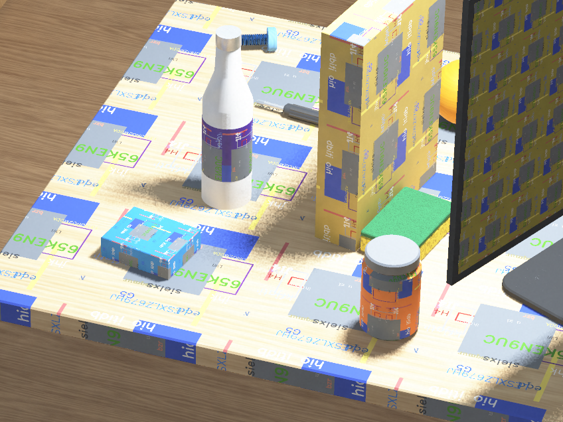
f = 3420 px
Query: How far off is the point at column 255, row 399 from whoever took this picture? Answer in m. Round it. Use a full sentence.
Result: The range from the camera to the point at column 255, row 399 is 4.9 metres.
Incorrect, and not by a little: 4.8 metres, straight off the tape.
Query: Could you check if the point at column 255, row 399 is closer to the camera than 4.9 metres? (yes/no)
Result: yes
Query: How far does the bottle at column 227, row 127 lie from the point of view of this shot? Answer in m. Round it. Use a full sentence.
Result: The bottle at column 227, row 127 is at a depth of 3.9 metres.
